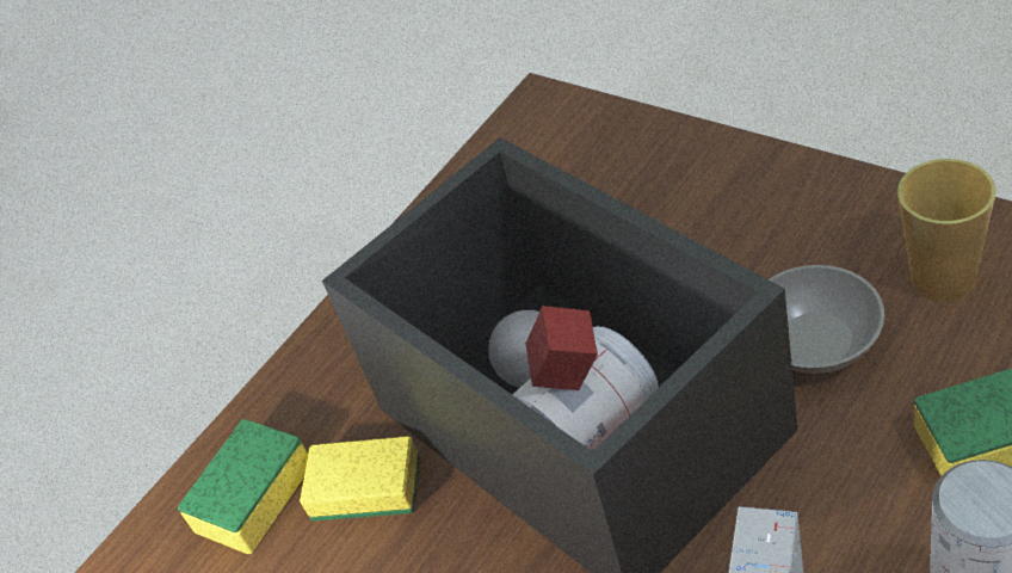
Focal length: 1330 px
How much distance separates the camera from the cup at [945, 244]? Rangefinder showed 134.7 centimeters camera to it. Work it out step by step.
Depth ≈ 134.7 cm (your figure)
Answer: 134.7 cm
